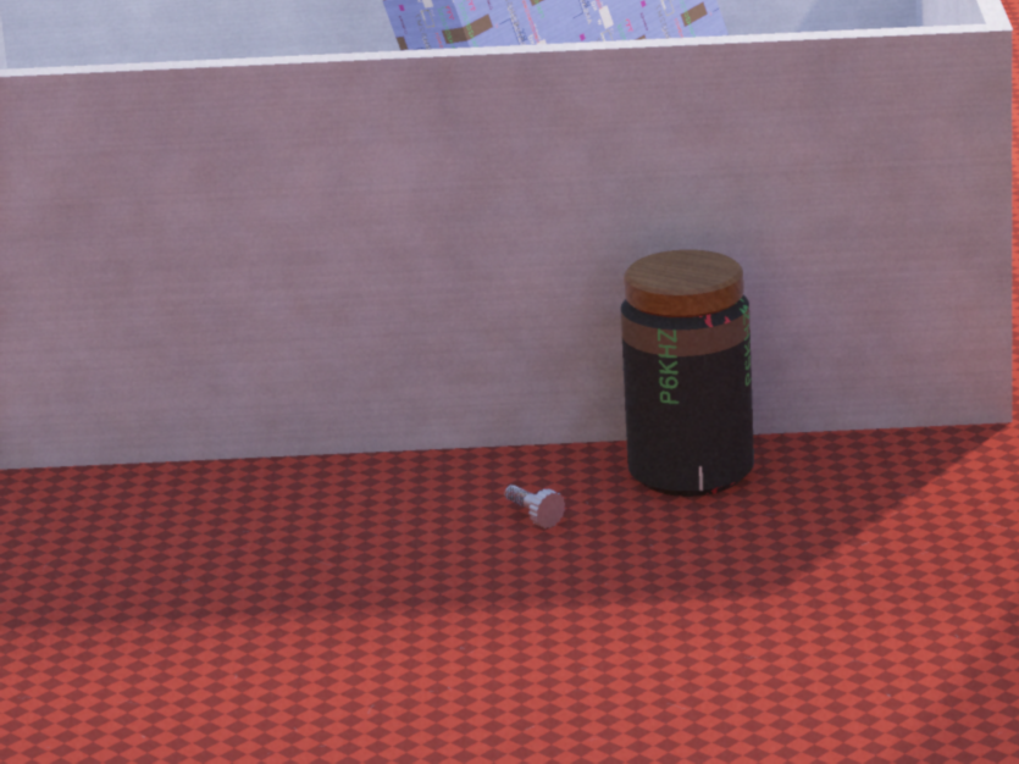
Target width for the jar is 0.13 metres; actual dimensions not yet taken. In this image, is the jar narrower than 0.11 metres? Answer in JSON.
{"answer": true}
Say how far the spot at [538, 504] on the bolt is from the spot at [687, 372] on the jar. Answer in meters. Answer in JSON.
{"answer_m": 0.1}
